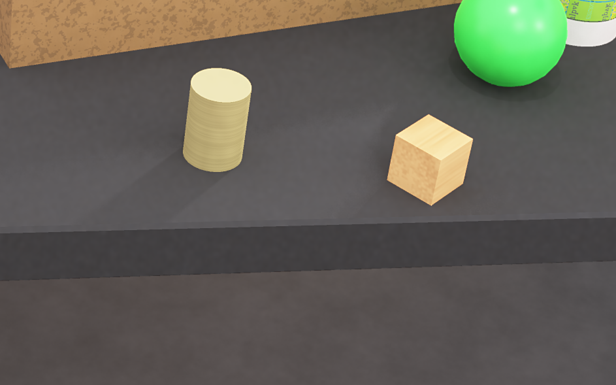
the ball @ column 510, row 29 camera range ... 89 centimetres
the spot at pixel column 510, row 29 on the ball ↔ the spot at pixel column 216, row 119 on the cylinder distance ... 16 centimetres
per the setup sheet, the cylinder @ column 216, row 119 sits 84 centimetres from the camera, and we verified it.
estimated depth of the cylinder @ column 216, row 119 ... 84 centimetres
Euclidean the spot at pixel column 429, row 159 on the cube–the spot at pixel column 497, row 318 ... 120 centimetres
